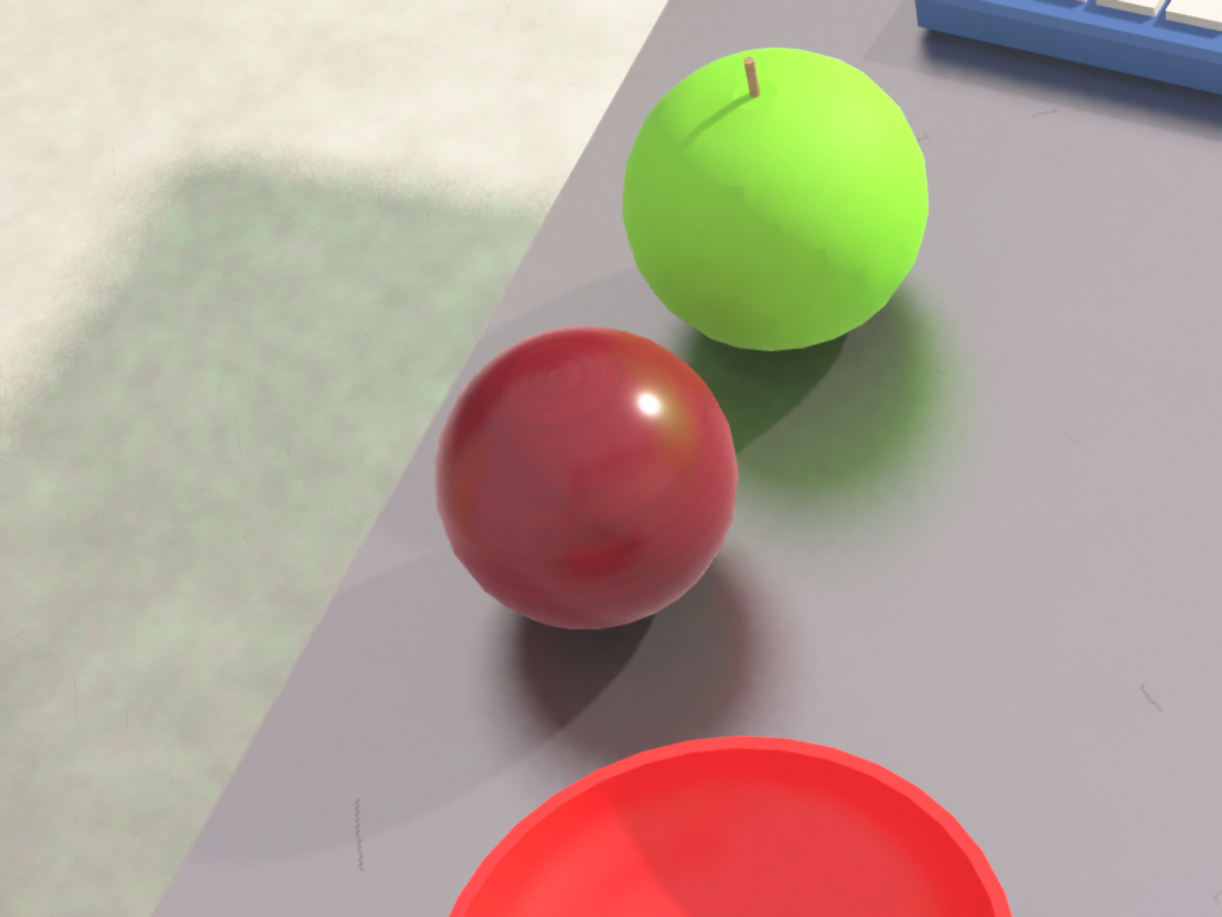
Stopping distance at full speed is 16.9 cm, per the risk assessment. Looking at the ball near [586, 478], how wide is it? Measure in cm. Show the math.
Depth: about 60.6 cm
Edges: (434, 477), (736, 477)
Size in pixels = 736 - 434 = 302 px
Focal length: about 2810 px
Real size = depth * size in pixels / focal length = 60.6 * 302 / 2810 = 6.5 cm
